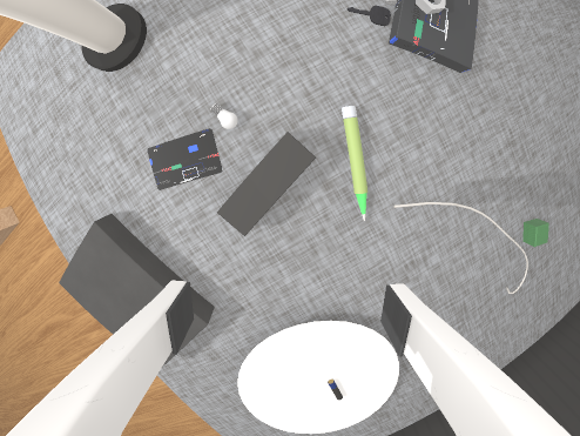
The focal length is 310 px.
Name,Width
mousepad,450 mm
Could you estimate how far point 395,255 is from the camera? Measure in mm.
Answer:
It's about 384 mm away.
